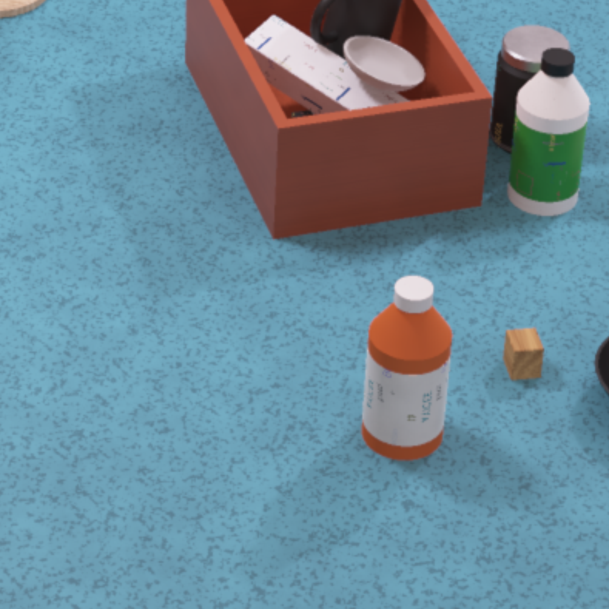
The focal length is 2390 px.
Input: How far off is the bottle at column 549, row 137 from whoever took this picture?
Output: 2.14m
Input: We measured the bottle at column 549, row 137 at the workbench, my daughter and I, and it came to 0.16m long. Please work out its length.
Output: 0.16m
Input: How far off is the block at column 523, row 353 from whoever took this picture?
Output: 1.97m
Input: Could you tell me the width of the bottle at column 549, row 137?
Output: 0.06m
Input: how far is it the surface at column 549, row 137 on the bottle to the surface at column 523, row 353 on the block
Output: 0.24m
